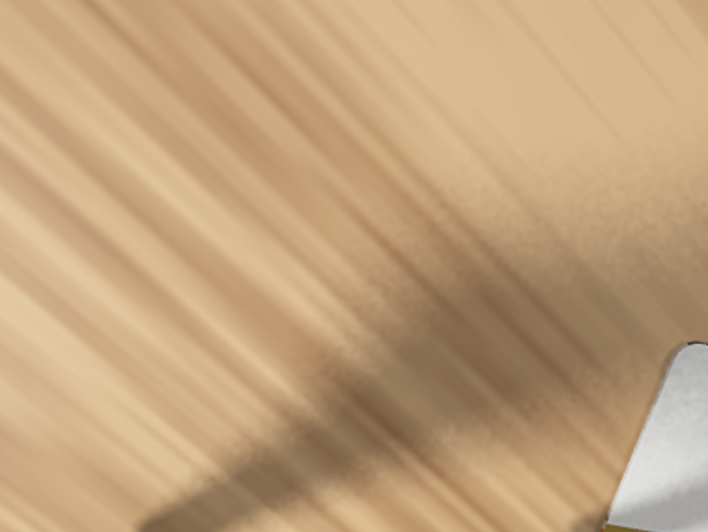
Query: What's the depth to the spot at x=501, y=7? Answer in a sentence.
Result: Its depth is about 10.2 cm.
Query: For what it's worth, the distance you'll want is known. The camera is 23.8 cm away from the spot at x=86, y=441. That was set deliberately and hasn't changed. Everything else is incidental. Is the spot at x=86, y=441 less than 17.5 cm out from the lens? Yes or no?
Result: No
